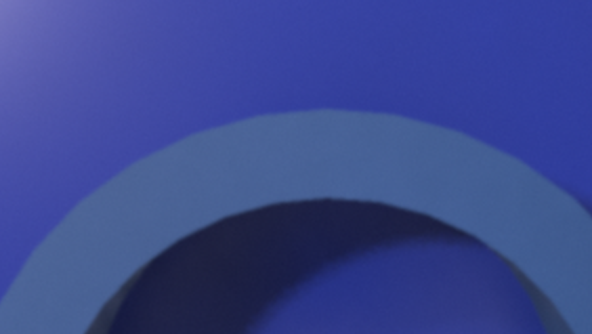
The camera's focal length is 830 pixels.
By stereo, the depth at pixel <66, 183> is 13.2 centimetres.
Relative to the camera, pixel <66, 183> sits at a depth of 13.2 centimetres.
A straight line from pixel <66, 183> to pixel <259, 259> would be 3.2 centimetres long.
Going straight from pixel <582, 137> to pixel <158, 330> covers 7.4 centimetres.
